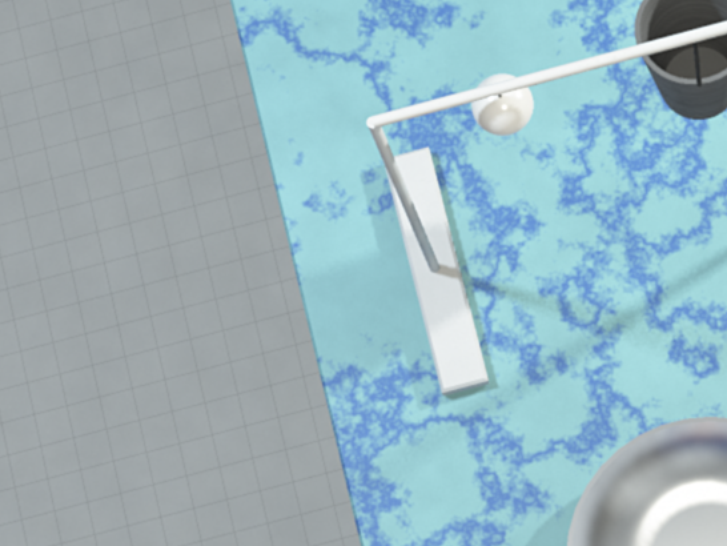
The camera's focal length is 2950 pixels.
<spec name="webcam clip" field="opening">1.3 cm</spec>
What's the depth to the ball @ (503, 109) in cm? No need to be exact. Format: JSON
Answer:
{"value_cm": 161}
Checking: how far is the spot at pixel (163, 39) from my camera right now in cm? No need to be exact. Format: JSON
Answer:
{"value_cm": 283}
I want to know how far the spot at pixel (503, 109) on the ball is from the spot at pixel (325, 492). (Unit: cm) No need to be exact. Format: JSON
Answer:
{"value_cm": 112}
